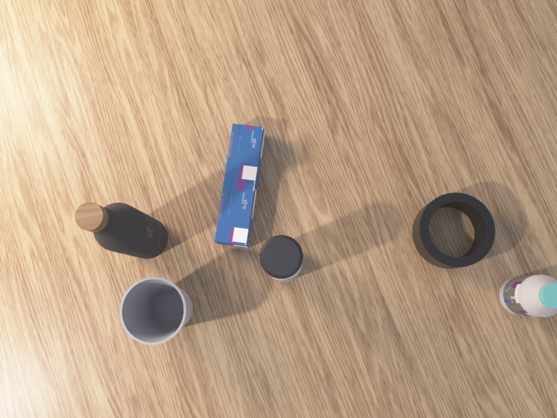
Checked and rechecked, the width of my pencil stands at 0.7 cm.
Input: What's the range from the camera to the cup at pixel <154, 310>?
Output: 79 cm
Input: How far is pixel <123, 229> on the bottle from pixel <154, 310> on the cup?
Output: 19.2 cm
